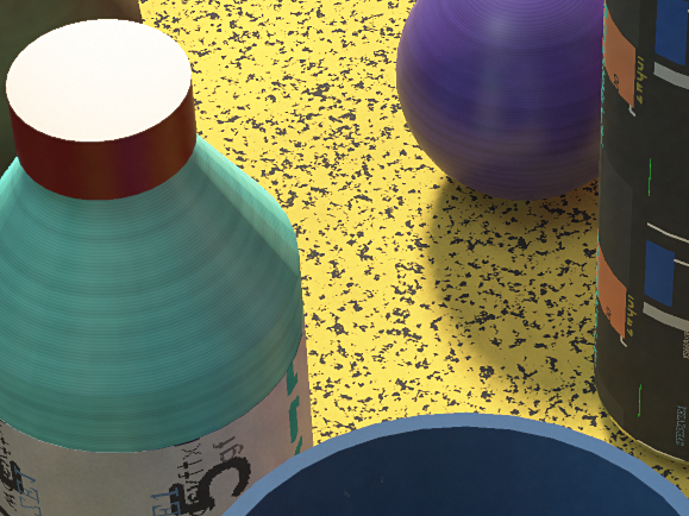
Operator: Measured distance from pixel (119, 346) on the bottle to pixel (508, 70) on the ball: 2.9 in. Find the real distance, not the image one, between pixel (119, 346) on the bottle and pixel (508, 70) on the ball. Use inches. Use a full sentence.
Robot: In the real scene, pixel (119, 346) on the bottle and pixel (508, 70) on the ball are separated by 2.9 in, point to point.
